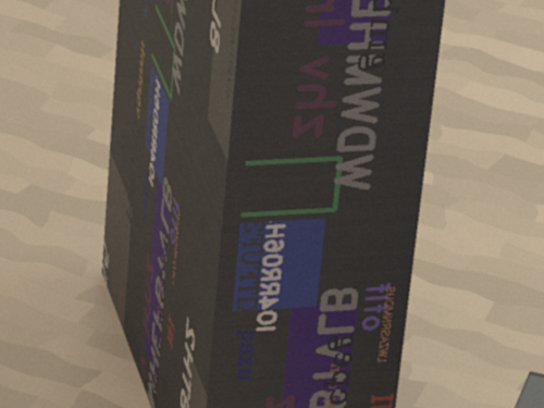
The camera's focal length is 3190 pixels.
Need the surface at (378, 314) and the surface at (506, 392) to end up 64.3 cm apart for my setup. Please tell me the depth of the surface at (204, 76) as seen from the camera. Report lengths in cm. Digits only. 98.7
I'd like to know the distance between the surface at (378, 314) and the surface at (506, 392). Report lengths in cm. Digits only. 12.5
